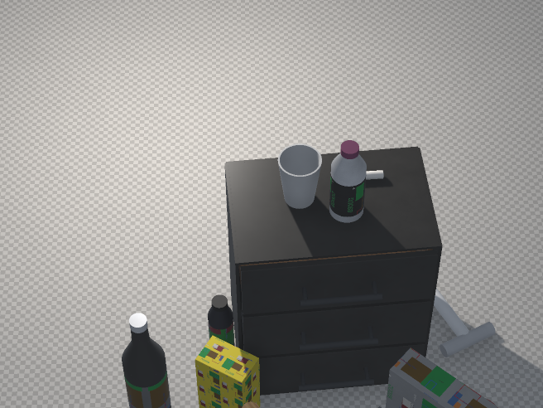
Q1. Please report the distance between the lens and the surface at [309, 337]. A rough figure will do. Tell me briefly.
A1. Maybe 2.4 metres.

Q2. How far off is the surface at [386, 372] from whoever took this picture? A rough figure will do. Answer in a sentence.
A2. That's 2.5 metres.

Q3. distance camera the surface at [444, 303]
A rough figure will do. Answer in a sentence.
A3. It's about 2.6 metres away.

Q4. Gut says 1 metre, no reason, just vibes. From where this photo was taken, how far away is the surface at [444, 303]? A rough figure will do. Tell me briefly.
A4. Close to 2.6 metres.

